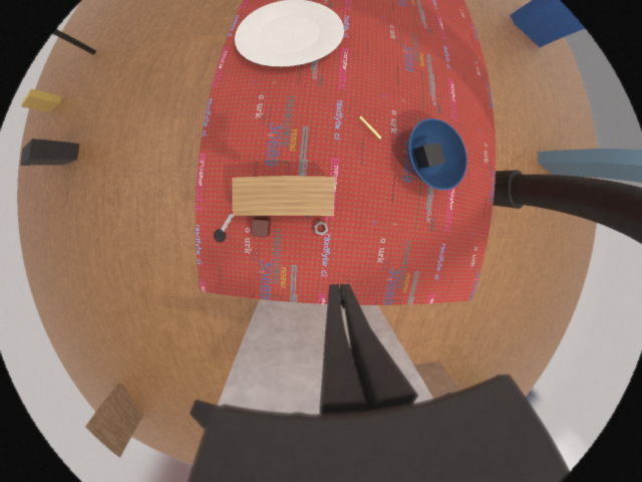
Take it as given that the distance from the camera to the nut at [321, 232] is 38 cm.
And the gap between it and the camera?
38 cm.
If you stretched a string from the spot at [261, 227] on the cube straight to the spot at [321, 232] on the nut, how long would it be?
~10.7 cm.
